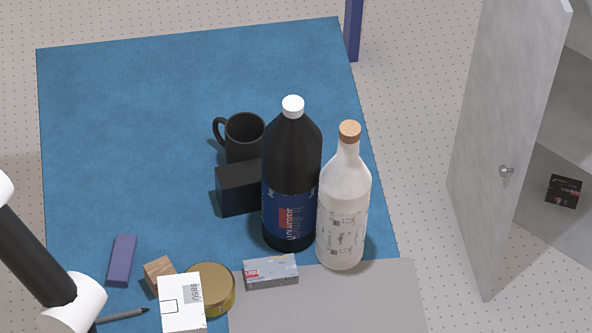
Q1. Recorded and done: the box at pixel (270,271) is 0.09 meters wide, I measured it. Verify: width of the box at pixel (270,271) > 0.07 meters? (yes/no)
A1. Yes.

